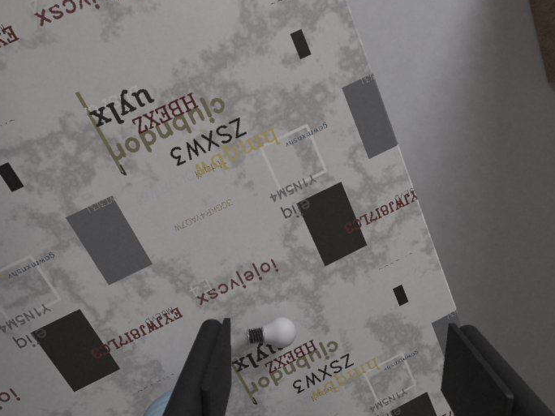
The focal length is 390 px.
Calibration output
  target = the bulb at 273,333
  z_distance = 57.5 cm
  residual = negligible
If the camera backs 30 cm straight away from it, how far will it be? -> 87.5 cm
